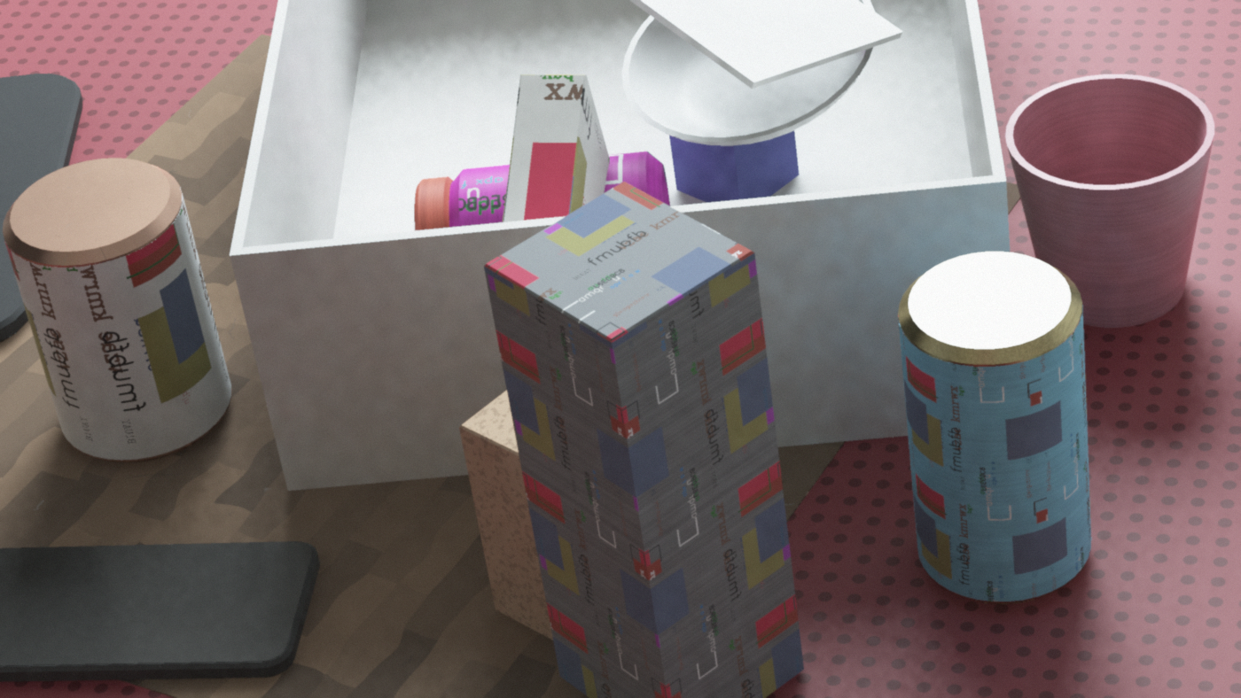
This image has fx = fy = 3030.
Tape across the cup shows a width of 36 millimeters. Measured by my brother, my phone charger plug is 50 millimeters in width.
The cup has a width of 36 millimeters.
